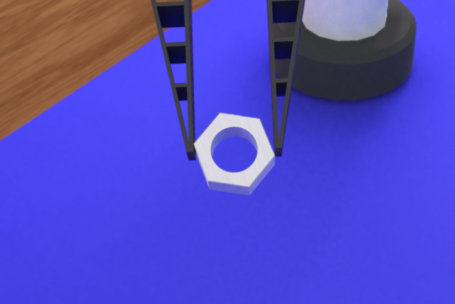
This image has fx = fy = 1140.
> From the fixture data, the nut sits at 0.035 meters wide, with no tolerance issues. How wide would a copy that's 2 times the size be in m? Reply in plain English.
That comes to 0.07 meters.
